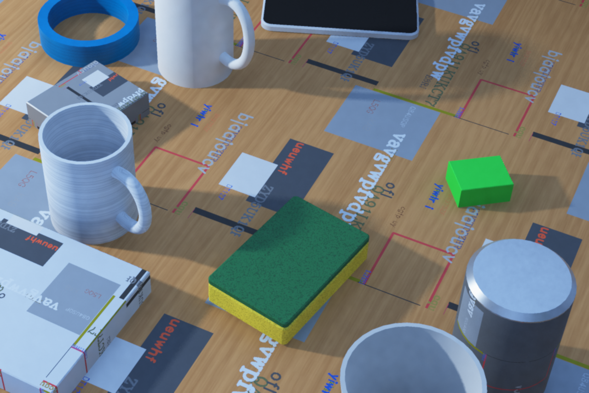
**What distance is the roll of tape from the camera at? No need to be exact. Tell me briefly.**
42 in.

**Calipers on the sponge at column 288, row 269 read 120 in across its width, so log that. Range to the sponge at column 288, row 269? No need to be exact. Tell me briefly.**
I'd say 35 in.

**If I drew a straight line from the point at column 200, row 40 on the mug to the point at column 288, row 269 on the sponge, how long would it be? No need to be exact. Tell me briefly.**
About 10 in, straight-line.

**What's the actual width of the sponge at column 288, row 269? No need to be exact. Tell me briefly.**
That 120 in doesn't fit this picture. I'd estimate 3 in.

